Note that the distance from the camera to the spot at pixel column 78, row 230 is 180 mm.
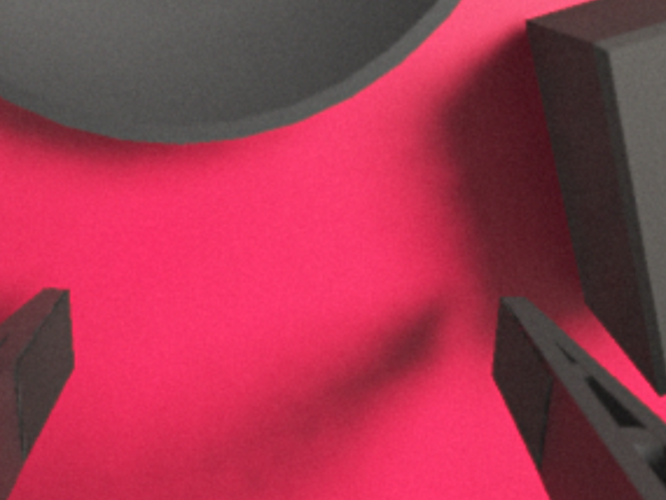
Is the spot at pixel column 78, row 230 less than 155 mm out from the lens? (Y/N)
N.
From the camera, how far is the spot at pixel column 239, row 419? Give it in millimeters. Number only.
204
